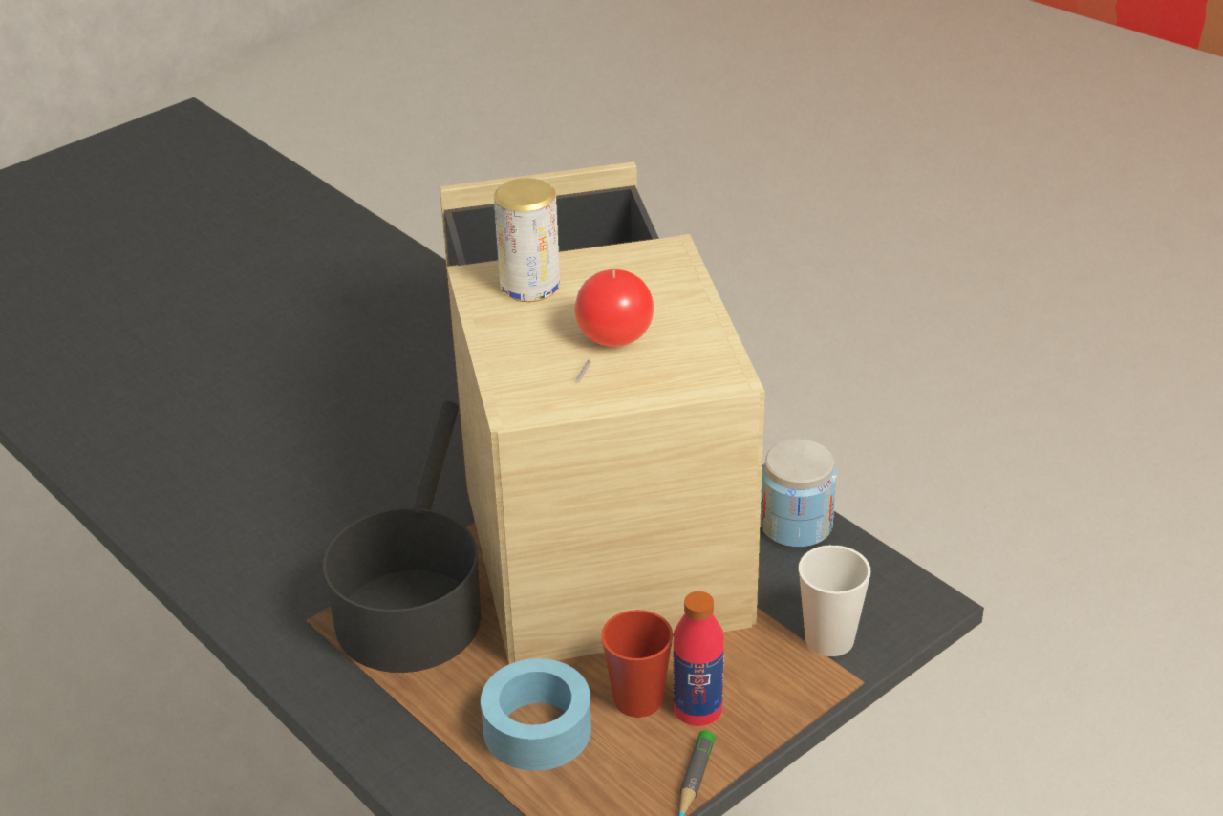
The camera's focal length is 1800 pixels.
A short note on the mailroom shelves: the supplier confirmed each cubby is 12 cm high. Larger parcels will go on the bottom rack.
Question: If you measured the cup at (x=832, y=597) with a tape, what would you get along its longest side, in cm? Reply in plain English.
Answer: The longest visible dimension of the cup at (x=832, y=597) is 12 cm.

